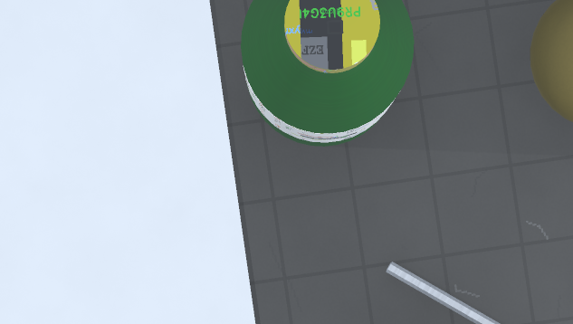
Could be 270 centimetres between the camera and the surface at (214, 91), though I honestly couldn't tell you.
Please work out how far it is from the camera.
198.3 centimetres
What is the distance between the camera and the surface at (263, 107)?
100.7 centimetres
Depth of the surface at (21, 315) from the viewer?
197.7 centimetres
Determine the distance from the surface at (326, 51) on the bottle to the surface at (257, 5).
9.1 centimetres
